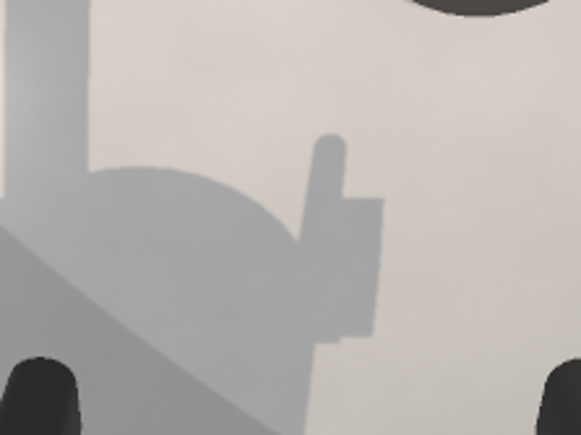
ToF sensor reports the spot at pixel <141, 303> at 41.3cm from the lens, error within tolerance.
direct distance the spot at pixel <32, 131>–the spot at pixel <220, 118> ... 8.4cm
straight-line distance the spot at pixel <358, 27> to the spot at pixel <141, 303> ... 17.8cm
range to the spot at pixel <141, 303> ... 41.3cm
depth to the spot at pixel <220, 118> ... 35.6cm
